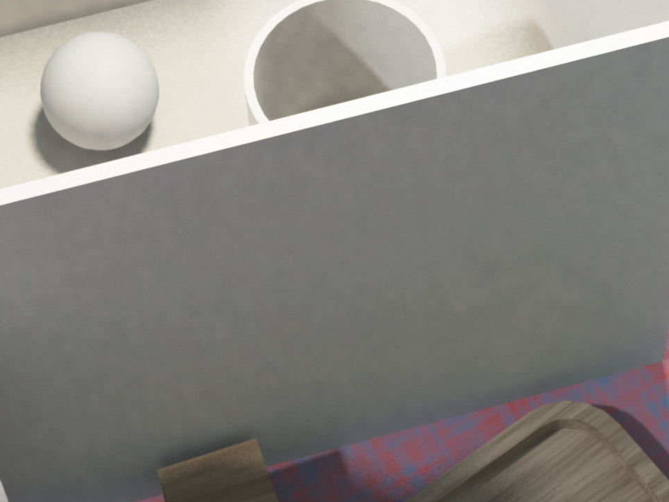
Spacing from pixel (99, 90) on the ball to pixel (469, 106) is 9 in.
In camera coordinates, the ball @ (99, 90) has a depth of 35 in.
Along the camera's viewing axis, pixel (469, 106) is 27 in out.
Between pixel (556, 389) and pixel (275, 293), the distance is 6 in.
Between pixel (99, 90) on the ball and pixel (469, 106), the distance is 9 in.
